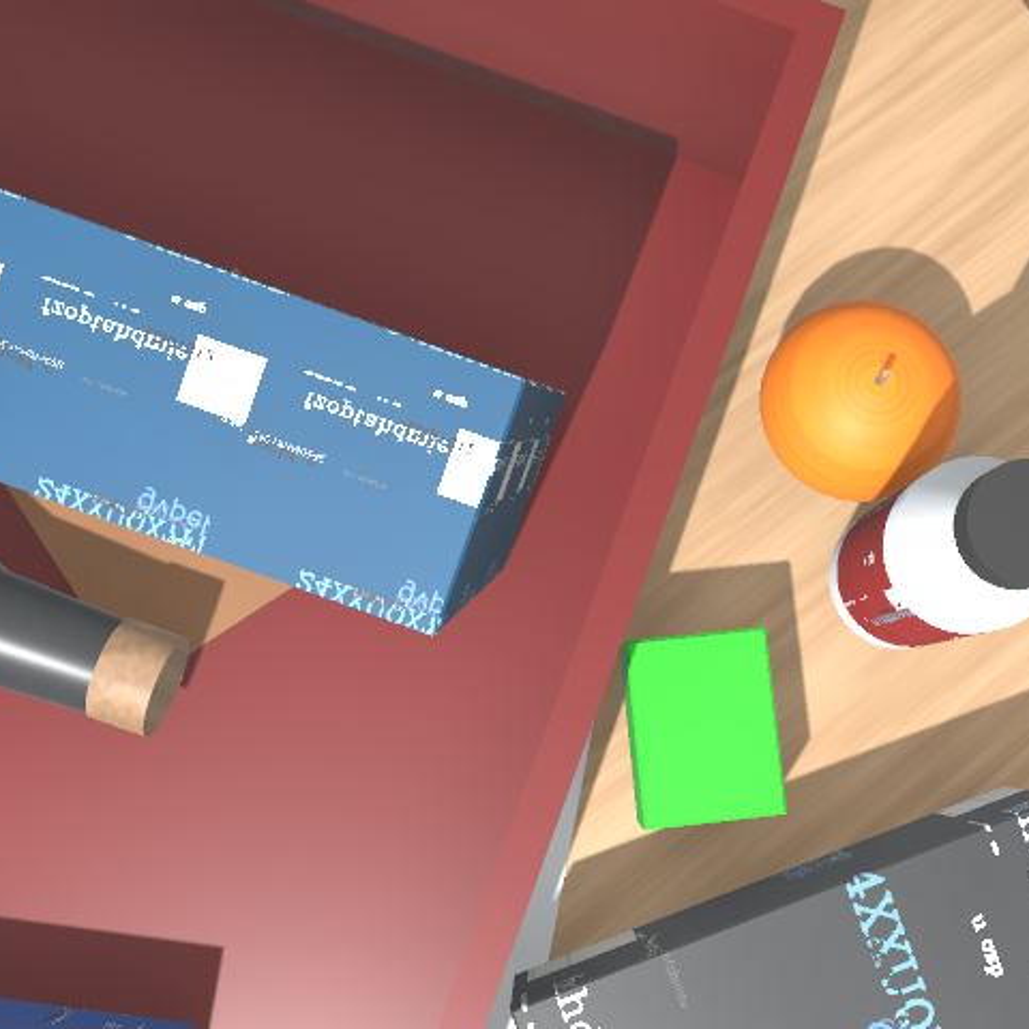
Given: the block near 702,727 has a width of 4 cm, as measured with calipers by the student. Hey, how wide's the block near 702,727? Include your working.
Actual span = 4.0 cm (from the question)
There's nothing to calculate: the width is 4.0 cm.
